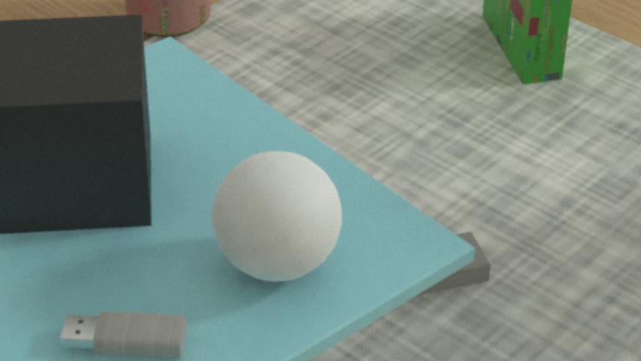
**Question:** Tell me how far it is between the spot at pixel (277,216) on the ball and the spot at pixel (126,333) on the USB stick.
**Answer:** 2.6 inches

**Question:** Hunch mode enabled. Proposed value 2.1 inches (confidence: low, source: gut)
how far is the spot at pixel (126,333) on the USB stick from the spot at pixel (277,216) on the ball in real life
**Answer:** 2.6 inches

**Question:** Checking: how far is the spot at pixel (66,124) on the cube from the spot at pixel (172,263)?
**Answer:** 2.6 inches

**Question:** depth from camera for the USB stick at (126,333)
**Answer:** 20 inches

